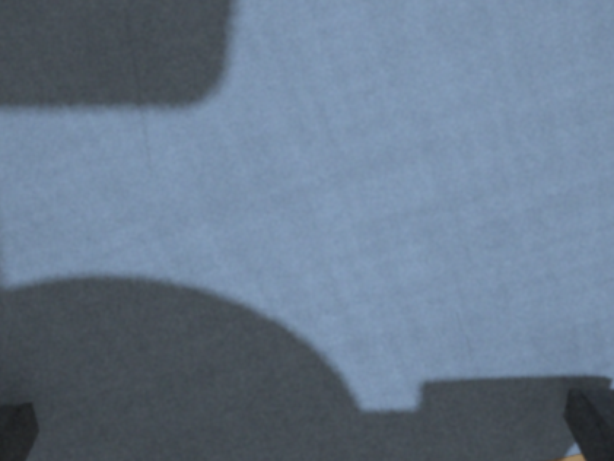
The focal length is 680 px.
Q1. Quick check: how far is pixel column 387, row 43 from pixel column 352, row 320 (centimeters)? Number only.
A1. 3.8

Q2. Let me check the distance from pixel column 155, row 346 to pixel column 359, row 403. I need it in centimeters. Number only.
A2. 3.1

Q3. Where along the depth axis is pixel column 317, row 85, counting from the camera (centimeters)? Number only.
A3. 7.5

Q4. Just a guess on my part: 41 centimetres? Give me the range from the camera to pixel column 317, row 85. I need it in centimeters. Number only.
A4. 7.5

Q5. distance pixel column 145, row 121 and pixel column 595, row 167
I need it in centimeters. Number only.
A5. 5.3

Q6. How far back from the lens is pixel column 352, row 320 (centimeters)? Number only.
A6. 9.2

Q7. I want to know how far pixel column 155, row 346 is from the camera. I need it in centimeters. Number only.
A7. 9.4

